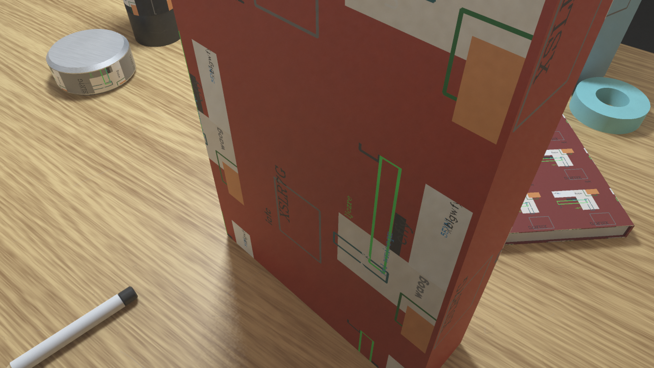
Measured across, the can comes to 0.082 meters.
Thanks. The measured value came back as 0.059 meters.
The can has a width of 0.059 meters.
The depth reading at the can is 0.368 meters.
